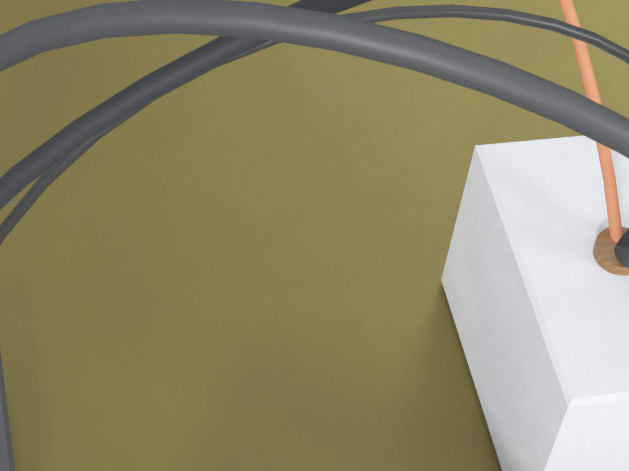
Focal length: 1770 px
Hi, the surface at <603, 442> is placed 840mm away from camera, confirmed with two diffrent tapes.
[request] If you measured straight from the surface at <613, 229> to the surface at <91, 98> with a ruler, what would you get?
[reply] 349mm
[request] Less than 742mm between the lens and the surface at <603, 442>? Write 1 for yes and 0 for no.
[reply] 0
